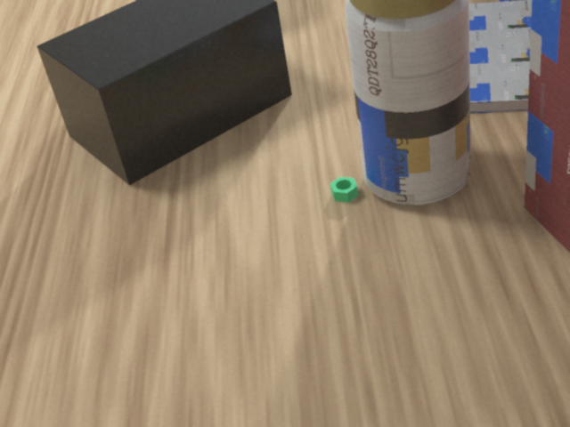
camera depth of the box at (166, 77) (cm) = 60.9
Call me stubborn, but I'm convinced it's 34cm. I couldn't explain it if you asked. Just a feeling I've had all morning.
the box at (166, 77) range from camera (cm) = 60.9
